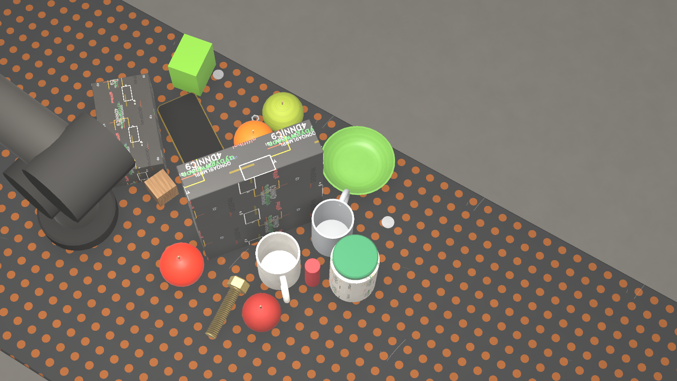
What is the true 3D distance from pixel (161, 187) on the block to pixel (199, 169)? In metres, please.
0.27 metres.

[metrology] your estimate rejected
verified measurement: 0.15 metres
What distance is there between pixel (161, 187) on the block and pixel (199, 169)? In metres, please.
0.15 metres.

